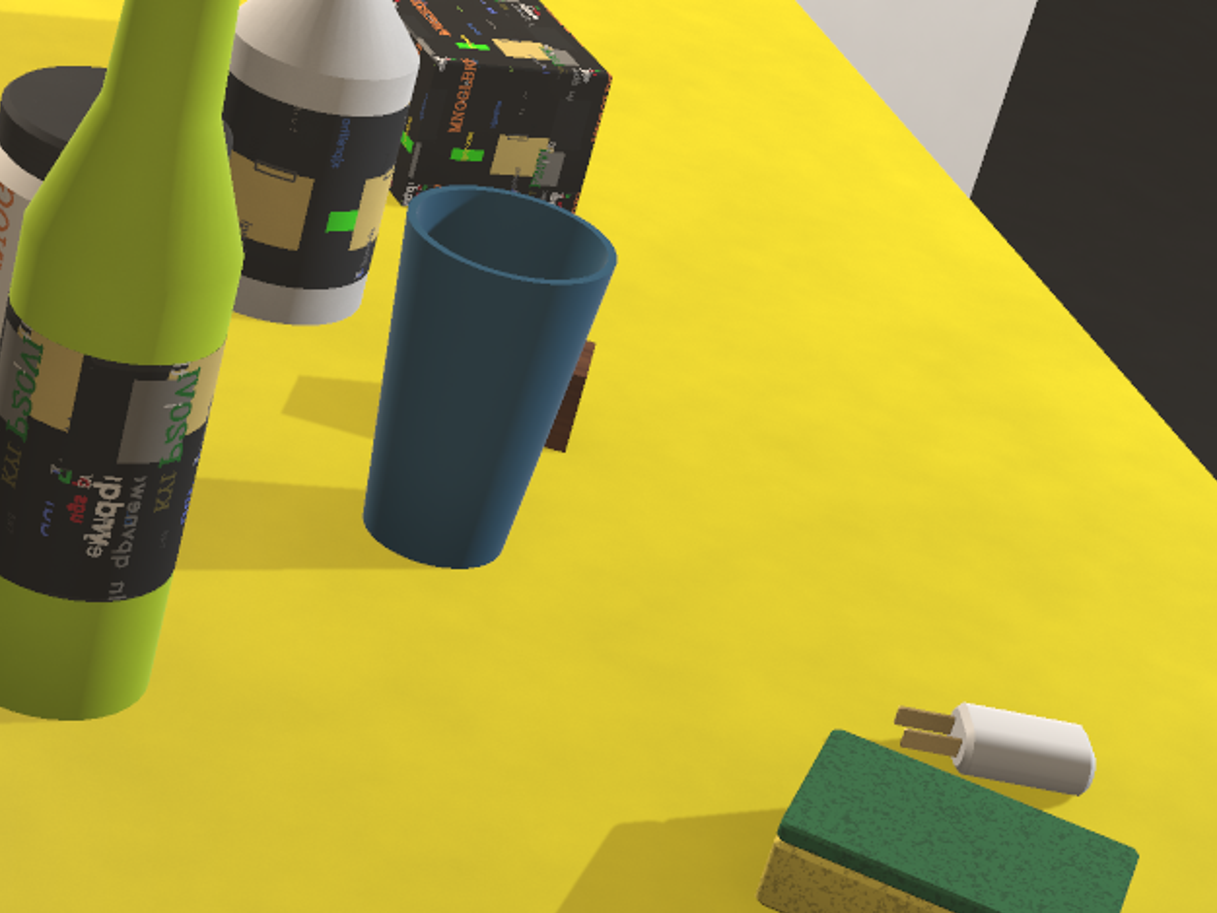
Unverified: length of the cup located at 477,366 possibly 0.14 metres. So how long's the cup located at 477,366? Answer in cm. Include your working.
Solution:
Depth ≈ 99.0 cm
Endpoints: (463, 568), (518, 193)
Apparent size = √((518 − 463)² + (568 − 193)²) = 379 px
Focal length ≈ 3060 px
Actual size = depth × apparent size / focal length = 99.0 × 379 / 3060 = 12.3 cm
